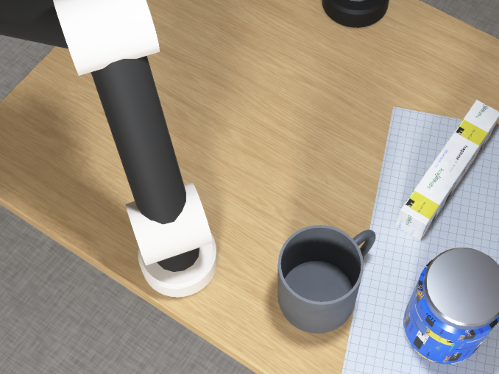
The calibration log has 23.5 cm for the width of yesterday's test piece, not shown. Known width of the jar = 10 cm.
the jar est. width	10 cm
